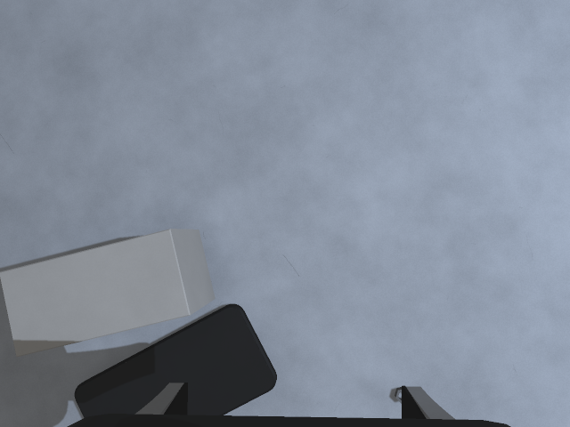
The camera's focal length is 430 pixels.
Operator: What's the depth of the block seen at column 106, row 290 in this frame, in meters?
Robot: Its depth is about 0.259 m.
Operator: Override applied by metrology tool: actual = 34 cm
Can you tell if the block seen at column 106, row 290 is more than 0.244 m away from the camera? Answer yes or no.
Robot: yes
